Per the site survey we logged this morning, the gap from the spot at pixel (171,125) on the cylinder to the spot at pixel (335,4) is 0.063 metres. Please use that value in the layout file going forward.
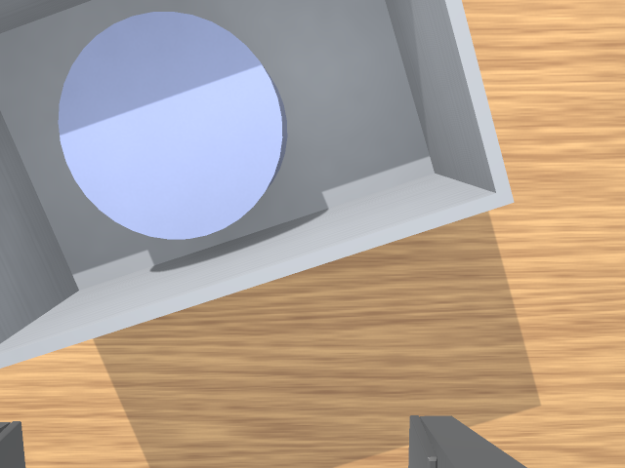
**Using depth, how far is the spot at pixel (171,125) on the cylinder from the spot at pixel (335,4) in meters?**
0.063 metres

